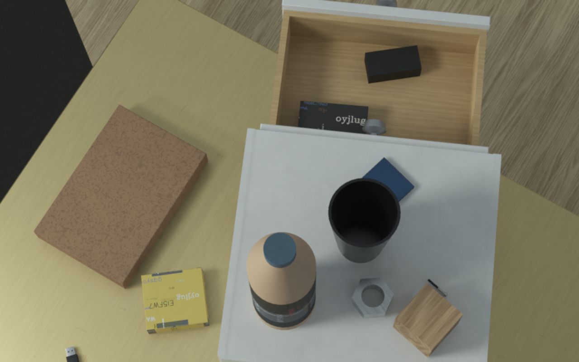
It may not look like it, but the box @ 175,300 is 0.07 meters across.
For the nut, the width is 0.03 meters.
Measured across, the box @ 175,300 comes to 0.07 meters.
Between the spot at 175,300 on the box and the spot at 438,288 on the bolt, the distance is 0.43 meters.
